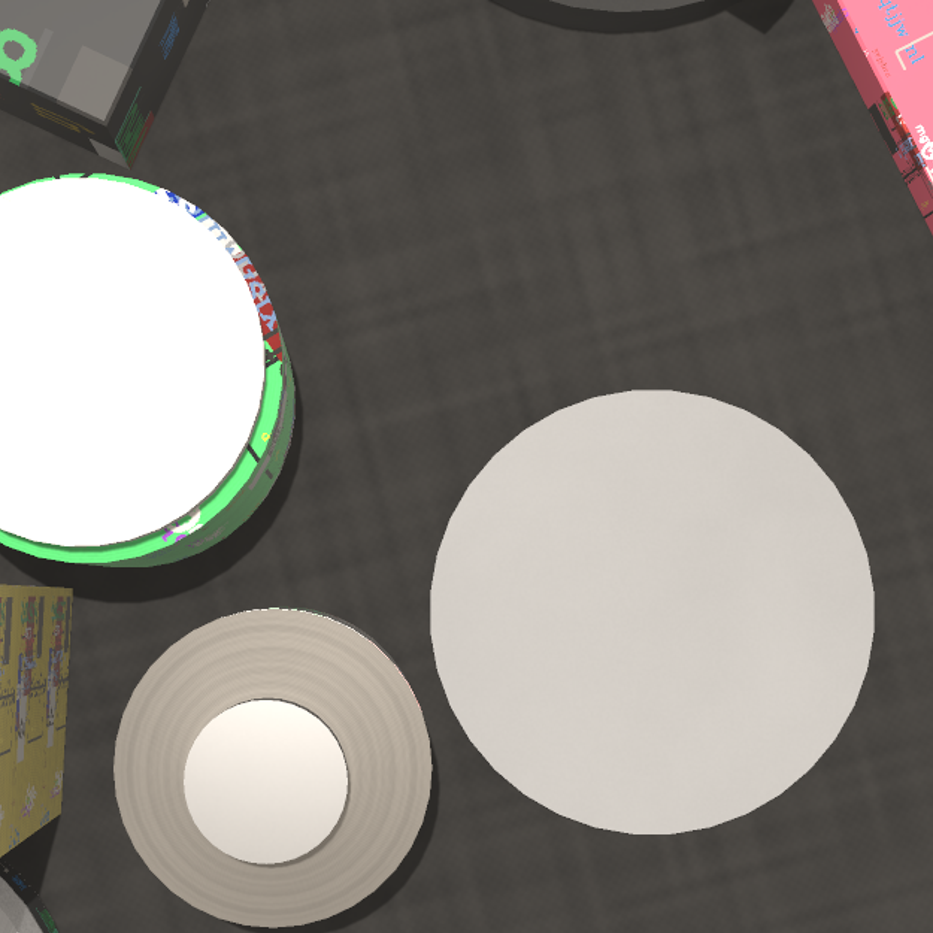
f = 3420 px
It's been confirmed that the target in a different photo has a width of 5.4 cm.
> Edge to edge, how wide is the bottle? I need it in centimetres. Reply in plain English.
6.2 cm or so.
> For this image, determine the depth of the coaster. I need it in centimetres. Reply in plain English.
Around 78.1 cm.
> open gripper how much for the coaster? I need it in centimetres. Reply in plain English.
Approximately 10.1 cm.
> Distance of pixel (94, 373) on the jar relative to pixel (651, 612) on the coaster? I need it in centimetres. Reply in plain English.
Just about 18.9 cm.
